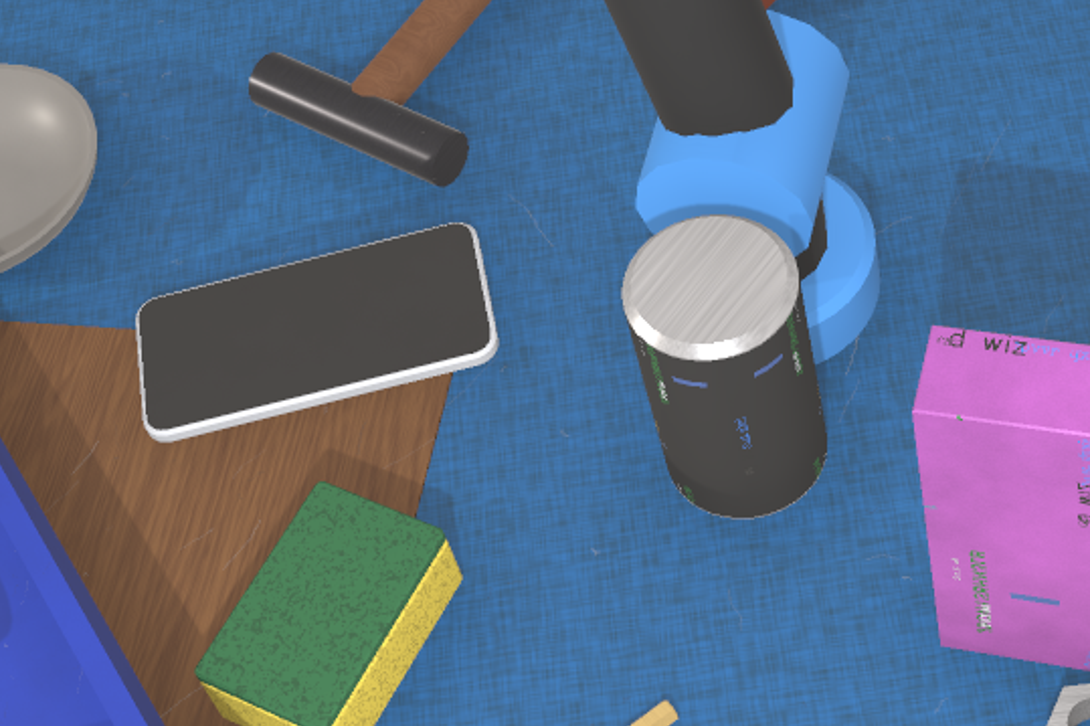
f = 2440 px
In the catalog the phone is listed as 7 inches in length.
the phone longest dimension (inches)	7
